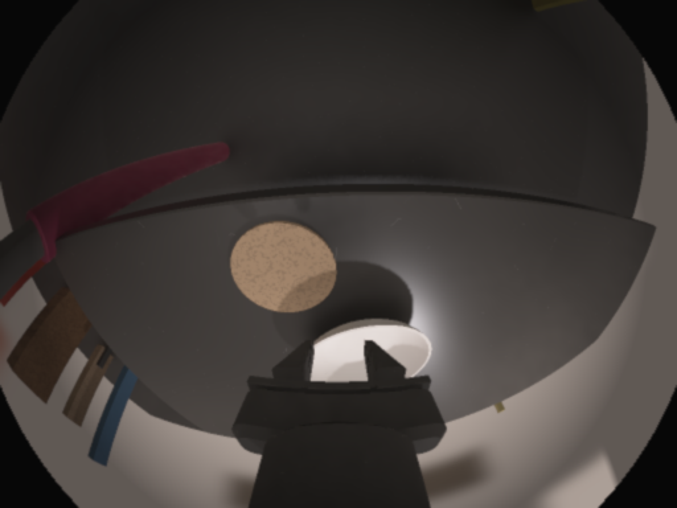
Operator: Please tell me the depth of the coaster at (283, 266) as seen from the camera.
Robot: around 177 millimeters
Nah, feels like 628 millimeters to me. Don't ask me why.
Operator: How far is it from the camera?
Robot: around 177 millimeters
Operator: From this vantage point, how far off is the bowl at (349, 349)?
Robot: around 239 millimeters
